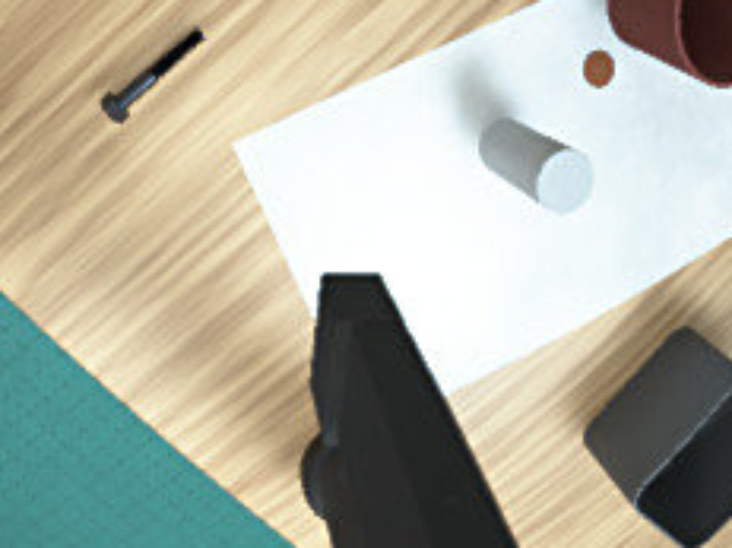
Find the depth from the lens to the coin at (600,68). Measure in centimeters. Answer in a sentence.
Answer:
I'd say 45 centimetres.
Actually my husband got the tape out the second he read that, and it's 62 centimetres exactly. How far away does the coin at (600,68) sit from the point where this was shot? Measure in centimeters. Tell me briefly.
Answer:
Depth: 62 centimetres.
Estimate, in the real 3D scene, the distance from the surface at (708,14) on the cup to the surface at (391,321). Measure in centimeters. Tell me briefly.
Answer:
56 centimetres
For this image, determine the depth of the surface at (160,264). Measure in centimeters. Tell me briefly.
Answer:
59.2 centimetres.
